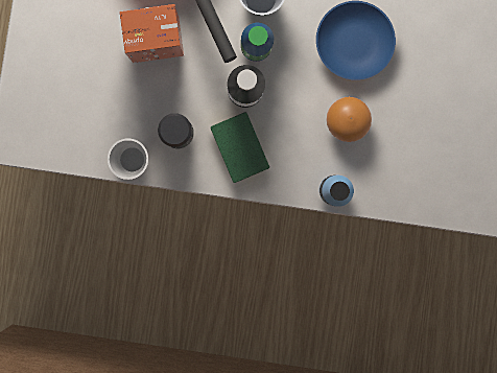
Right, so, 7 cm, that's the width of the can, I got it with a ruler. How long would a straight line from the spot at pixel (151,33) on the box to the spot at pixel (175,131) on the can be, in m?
0.2

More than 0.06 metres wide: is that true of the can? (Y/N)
Y

